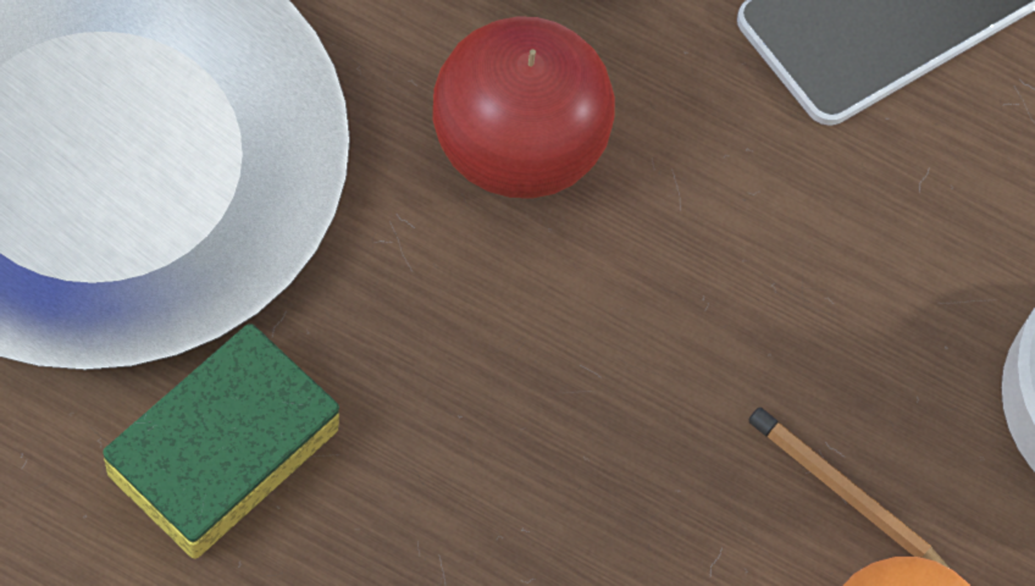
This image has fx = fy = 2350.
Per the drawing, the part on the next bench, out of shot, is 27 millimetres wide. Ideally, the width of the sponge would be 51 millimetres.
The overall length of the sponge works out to 90 millimetres.
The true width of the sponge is 60 millimetres.
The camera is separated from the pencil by 1036 millimetres.
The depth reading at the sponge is 1002 millimetres.
